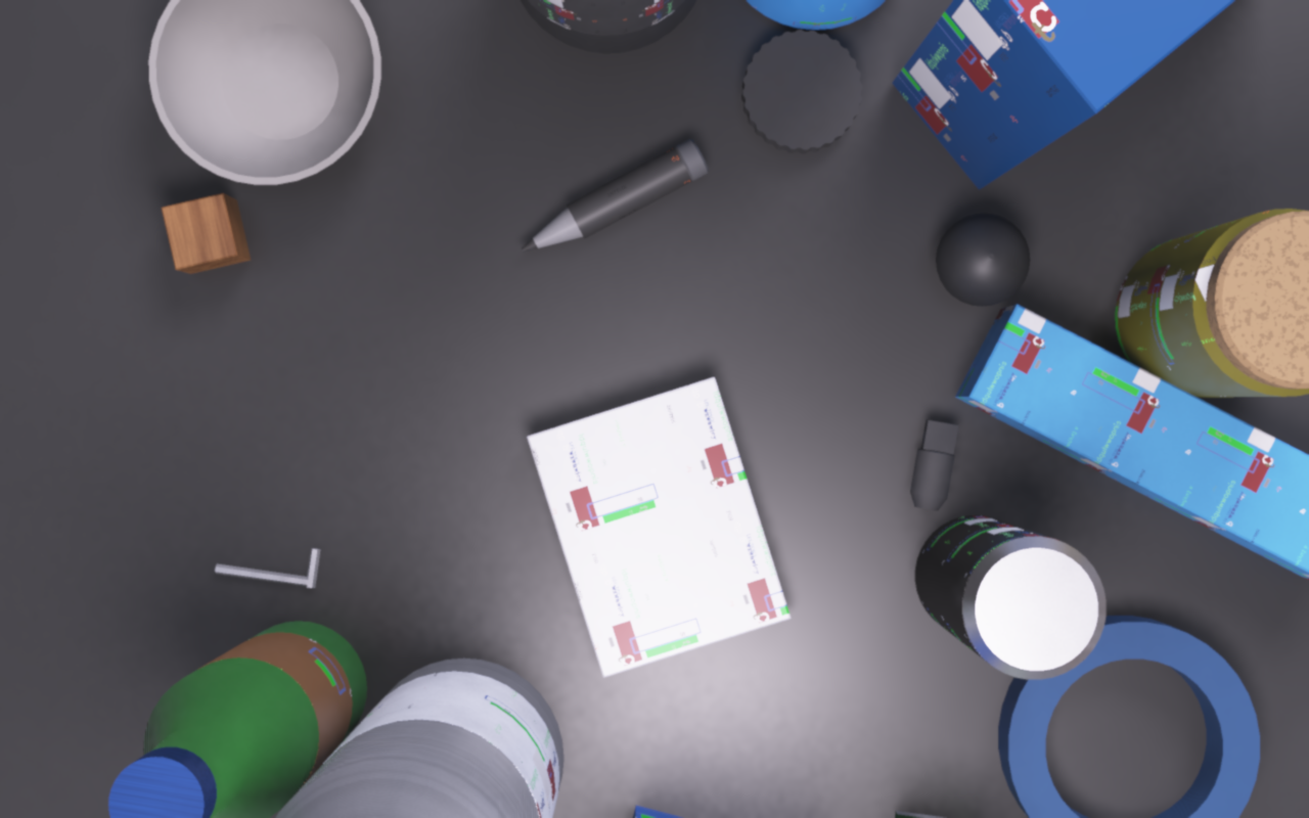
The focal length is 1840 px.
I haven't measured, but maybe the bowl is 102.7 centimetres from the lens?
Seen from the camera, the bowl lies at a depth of 80.3 centimetres.
